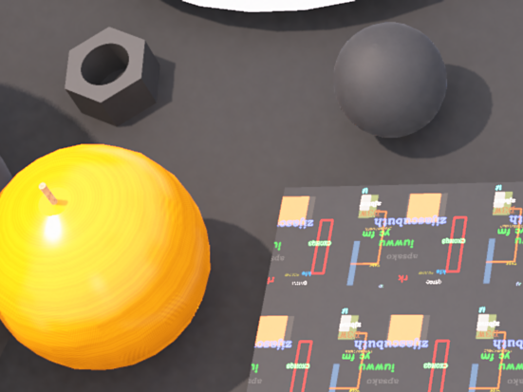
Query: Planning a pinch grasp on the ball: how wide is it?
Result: roughly 42 mm
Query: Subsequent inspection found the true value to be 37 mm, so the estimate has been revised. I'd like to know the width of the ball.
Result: 37 mm
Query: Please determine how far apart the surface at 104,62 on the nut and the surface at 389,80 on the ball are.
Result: roughly 125 mm
